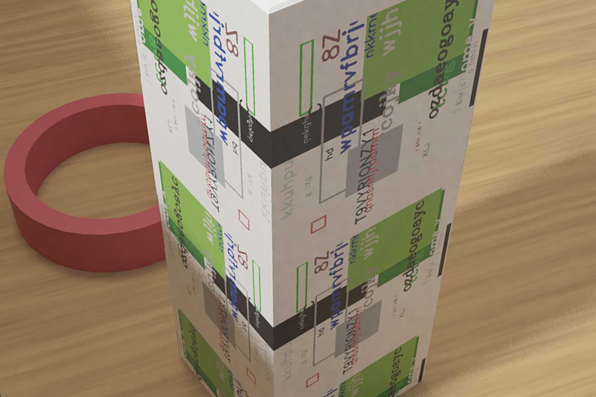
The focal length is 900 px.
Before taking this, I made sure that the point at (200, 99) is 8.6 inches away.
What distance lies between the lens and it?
8.6 inches.

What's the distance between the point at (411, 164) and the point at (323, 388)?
3.4 inches.

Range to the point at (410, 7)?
7.8 inches.

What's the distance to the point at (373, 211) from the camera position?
9.4 inches.

